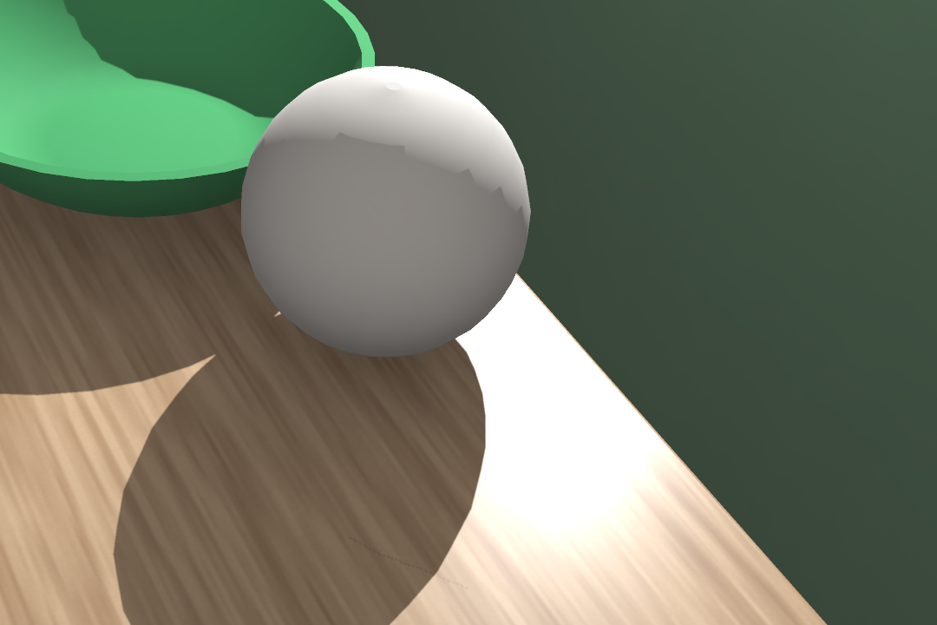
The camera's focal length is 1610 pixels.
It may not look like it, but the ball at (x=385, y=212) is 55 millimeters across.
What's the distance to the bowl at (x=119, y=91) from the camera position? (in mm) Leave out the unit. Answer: 394
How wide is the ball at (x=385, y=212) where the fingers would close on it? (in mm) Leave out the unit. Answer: 55
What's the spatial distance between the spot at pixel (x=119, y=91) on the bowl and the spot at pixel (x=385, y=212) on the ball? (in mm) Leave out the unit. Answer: 130
